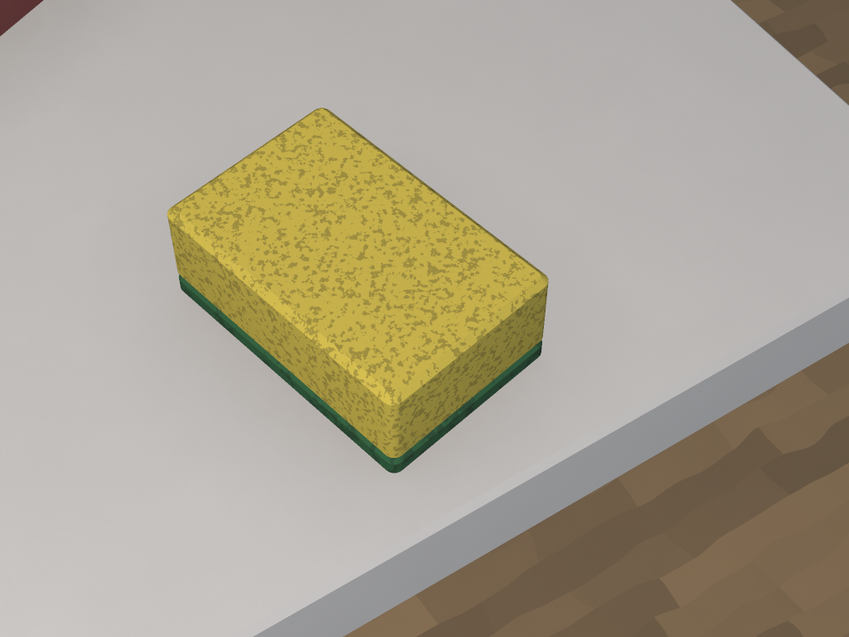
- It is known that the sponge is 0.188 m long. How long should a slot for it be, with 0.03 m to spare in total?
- 0.218 m
